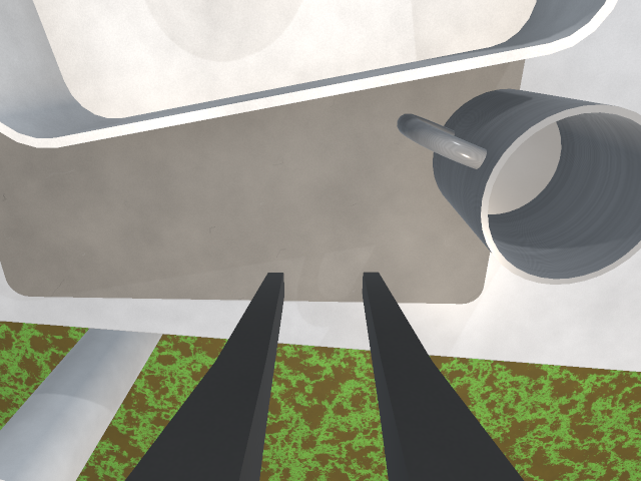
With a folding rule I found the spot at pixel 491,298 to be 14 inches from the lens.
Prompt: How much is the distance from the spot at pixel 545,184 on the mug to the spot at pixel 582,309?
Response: 4.8 inches

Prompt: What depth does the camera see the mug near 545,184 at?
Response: 12.3 inches

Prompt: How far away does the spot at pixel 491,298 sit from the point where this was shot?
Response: 14 inches

